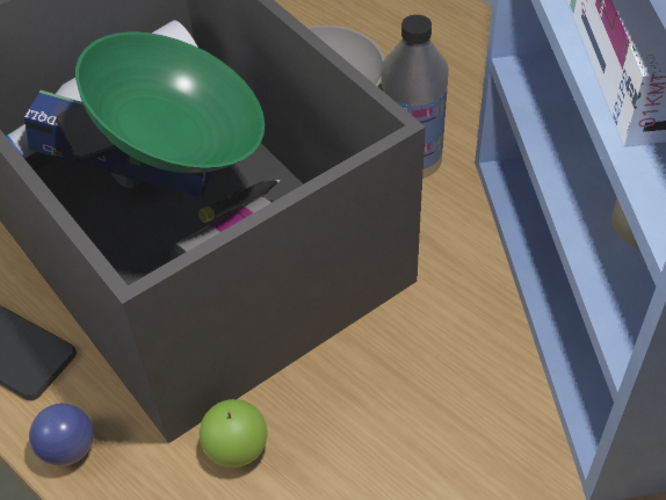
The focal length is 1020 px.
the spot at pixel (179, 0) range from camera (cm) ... 113.9
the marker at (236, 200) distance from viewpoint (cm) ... 100.8
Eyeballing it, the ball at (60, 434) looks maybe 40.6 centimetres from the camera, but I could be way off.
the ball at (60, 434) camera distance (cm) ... 89.3
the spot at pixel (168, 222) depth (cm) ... 110.8
